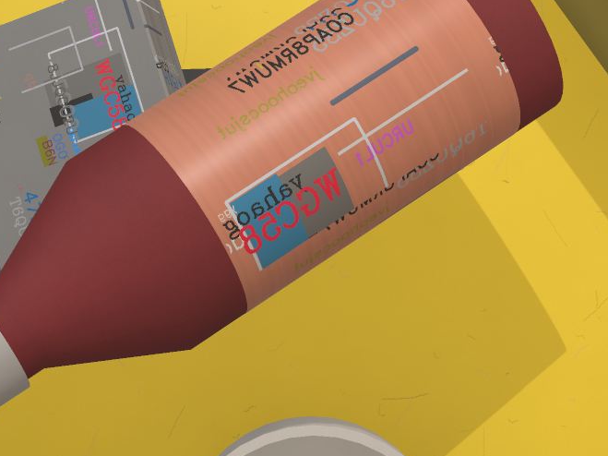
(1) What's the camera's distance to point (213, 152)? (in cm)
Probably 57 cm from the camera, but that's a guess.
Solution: 63
